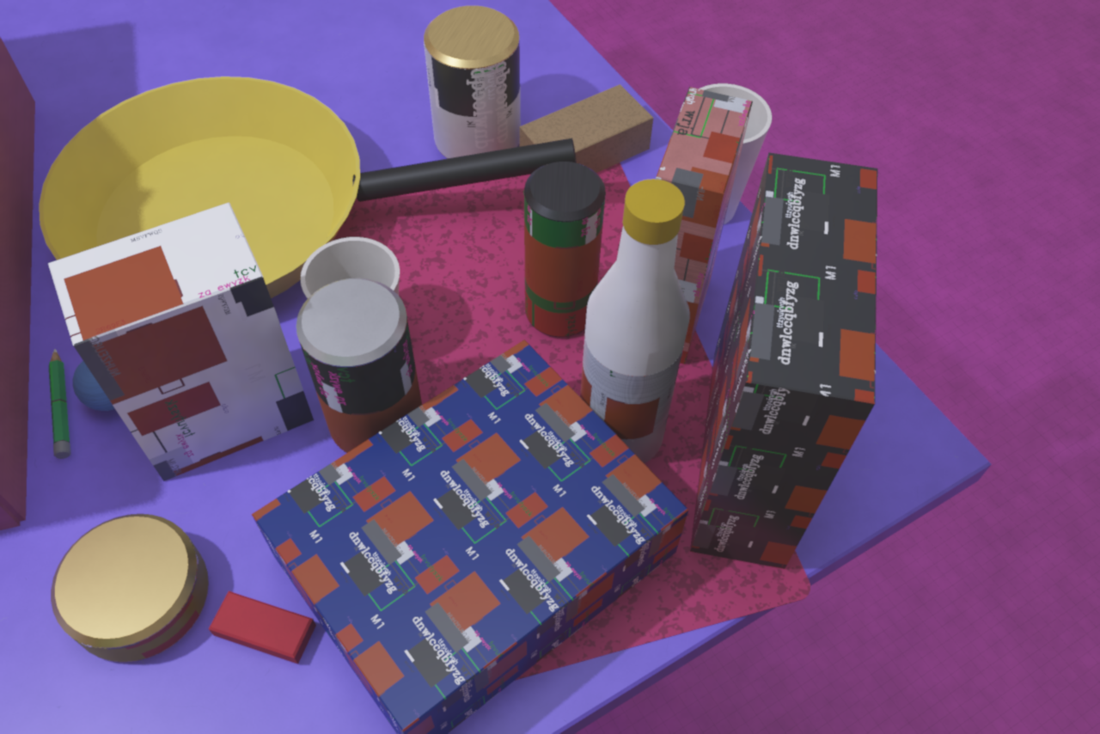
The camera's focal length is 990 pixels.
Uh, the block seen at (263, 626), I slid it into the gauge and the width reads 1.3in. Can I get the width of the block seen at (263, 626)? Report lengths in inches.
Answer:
1.3
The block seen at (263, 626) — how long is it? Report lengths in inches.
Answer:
2.8
